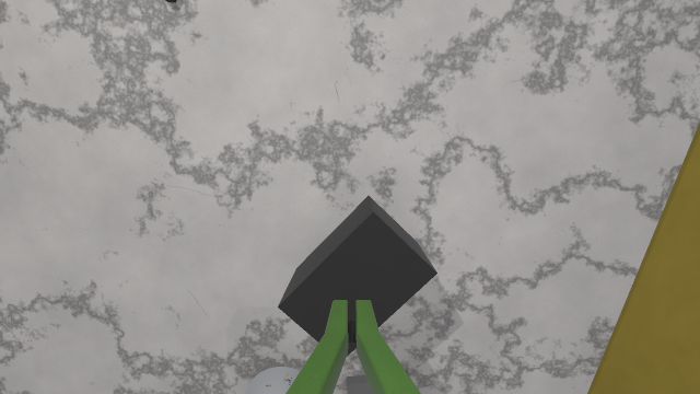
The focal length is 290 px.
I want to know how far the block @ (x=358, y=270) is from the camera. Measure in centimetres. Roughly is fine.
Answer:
roughly 17 centimetres
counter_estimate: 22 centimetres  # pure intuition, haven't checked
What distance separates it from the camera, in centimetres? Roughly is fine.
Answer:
roughly 17 centimetres
